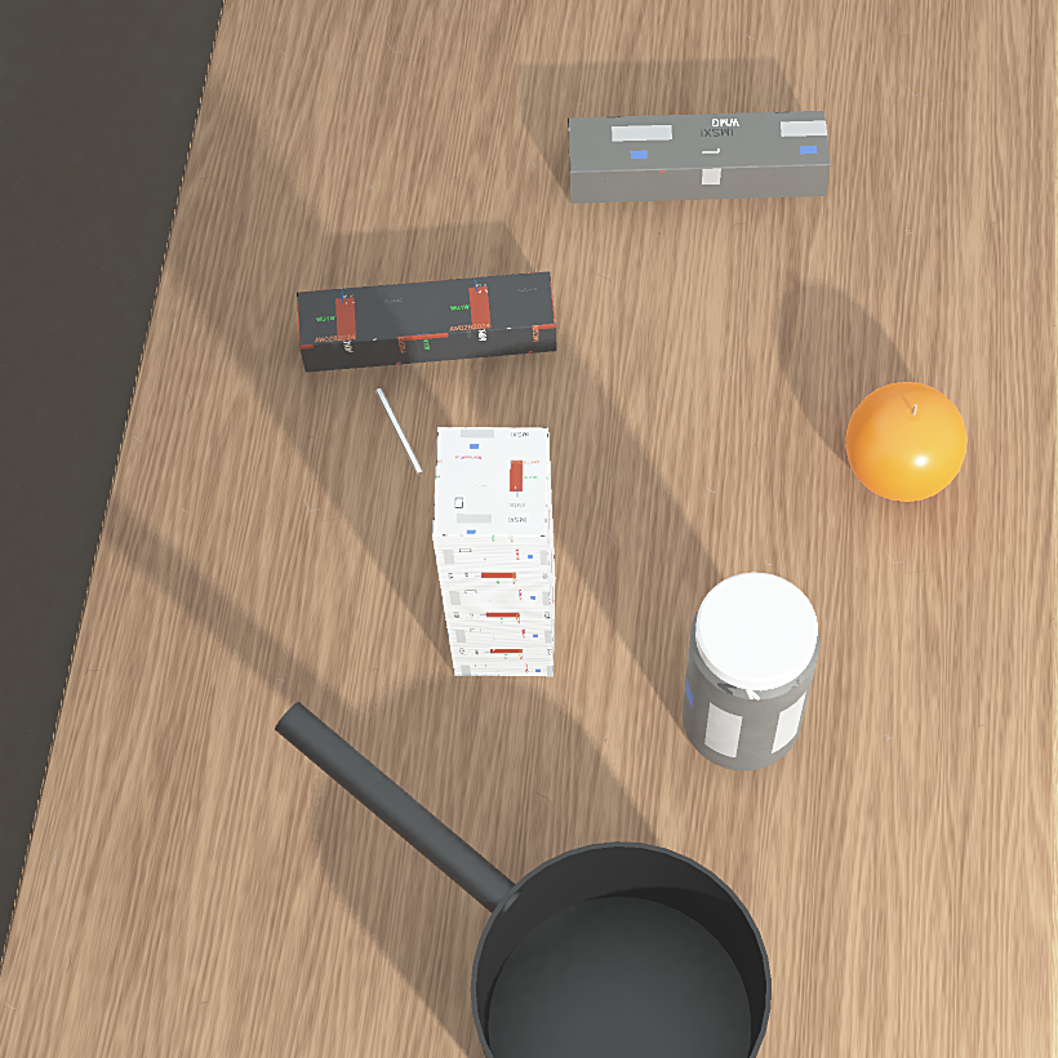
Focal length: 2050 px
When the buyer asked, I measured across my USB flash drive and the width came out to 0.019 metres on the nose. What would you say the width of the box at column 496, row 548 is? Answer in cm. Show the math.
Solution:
Distance from the camera ≈ 117.4 cm
Endpoints: (435, 551), (552, 551)
Apparent size = 552 - 435 = 117 px
Actual size = distance from the camera × apparent size / focal length = 117.4 × 117 / 2050 = 6.7 cm
